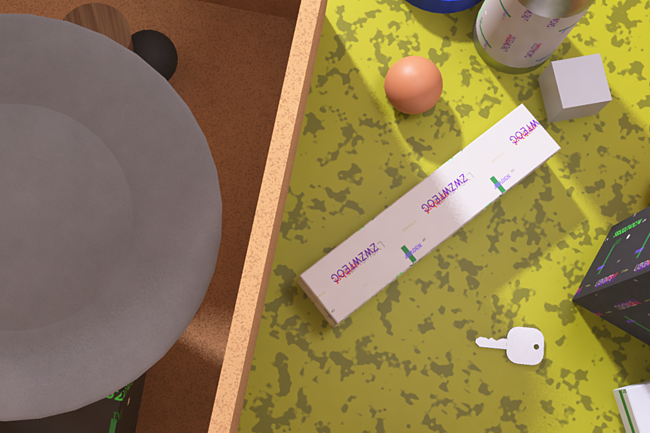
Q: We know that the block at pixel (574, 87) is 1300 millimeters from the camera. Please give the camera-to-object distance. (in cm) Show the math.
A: Distance = 130.0 cm, as given
So the depth is 130.0 cm.
